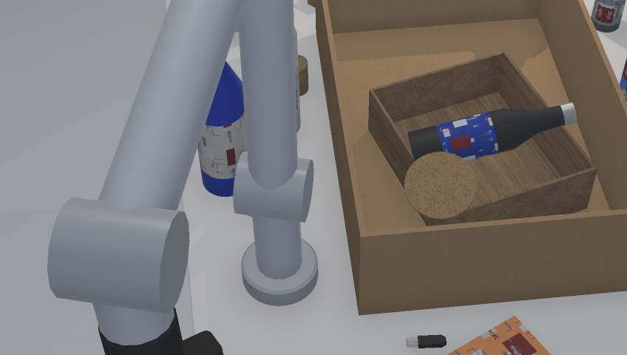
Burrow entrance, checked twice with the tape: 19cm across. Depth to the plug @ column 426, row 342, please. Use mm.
The camera is 1414 millimetres from the plug @ column 426, row 342.
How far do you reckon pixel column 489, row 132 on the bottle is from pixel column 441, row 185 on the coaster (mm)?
Around 102 millimetres, point to point.
